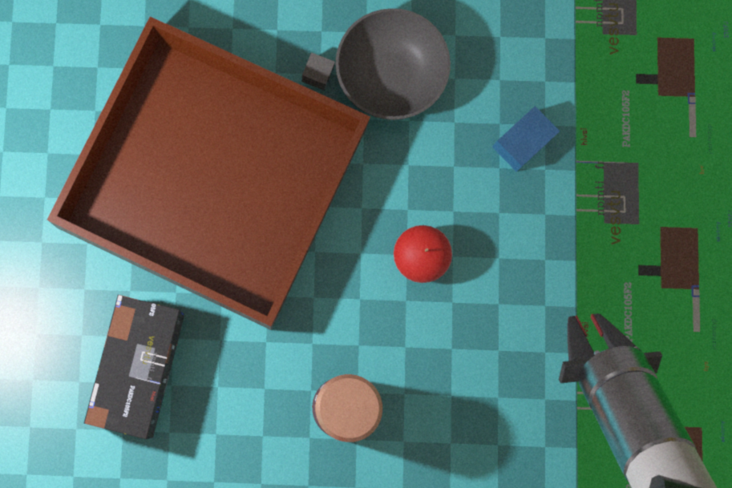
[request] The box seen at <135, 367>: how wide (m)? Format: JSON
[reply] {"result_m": 0.07}
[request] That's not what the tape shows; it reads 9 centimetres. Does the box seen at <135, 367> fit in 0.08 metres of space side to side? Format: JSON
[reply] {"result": false}
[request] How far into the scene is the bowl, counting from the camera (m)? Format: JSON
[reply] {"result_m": 1.77}
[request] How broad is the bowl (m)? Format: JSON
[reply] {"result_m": 0.16}
